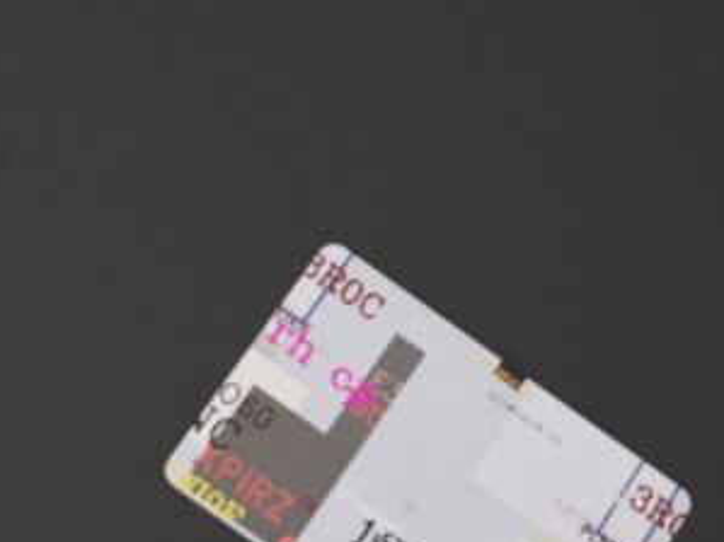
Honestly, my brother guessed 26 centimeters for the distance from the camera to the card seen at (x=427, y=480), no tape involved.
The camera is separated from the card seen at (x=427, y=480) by 26.9 centimeters.
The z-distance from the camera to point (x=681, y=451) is 27.5 centimeters.
